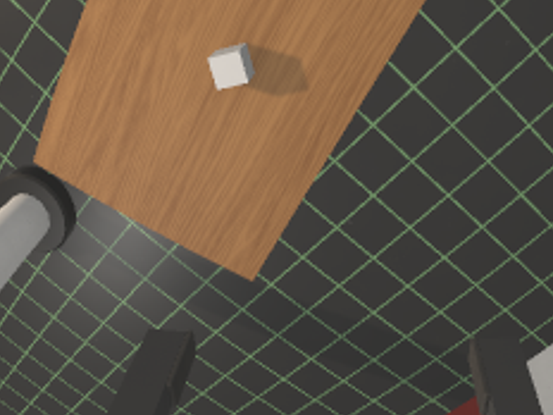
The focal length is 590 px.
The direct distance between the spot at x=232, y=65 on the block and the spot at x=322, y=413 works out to 42 cm.
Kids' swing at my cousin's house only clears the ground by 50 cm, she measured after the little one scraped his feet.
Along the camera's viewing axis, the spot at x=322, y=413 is 66 cm out.
